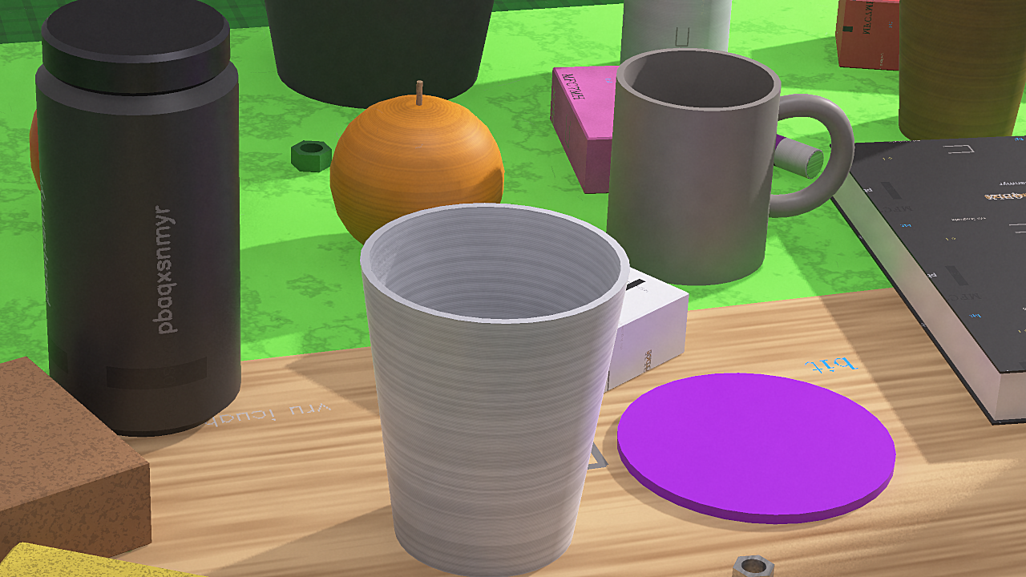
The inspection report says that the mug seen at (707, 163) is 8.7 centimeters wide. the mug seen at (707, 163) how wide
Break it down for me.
Real size ≈ 8.7 cm (as stated)
Answer: 8.7 cm
